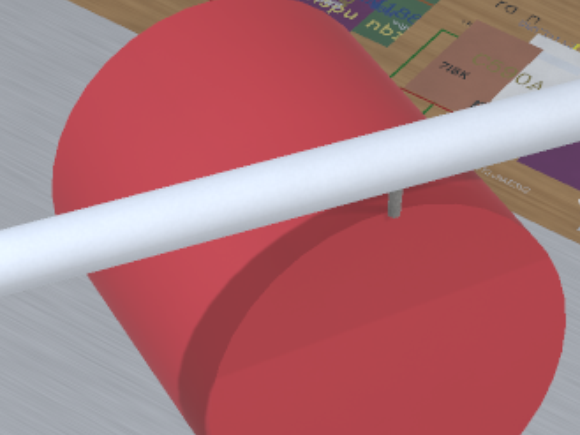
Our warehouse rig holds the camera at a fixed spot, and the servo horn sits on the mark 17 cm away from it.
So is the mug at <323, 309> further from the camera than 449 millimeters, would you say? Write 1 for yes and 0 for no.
1
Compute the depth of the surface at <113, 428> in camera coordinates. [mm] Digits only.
996
